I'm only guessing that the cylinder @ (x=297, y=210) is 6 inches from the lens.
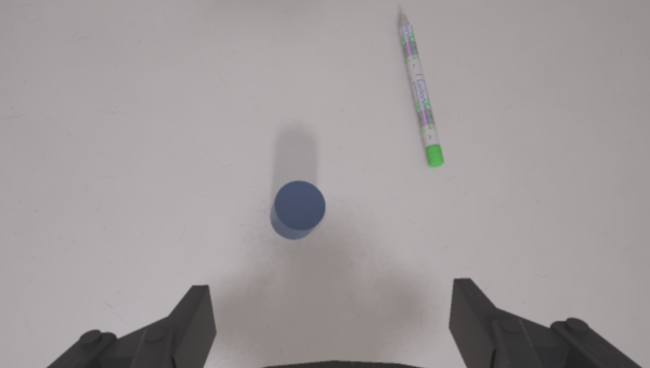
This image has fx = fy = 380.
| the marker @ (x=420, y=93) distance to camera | 12 inches. |
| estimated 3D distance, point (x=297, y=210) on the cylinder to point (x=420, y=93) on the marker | 6 inches. |
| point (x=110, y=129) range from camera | 10 inches. |
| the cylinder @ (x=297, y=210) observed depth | 9 inches. |
